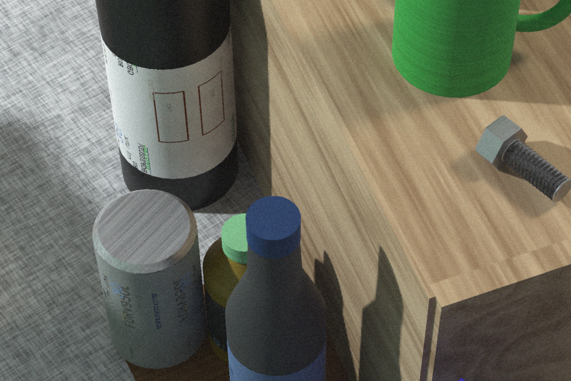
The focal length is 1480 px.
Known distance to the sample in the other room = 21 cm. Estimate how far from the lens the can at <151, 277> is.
92.4 cm.
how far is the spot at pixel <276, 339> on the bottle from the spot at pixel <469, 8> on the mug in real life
21.8 cm.
